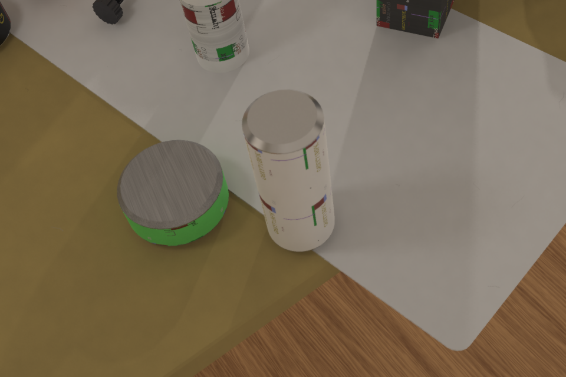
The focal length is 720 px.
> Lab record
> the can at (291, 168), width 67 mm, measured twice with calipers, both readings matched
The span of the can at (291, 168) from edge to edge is 67 mm.
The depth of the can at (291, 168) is 608 mm.
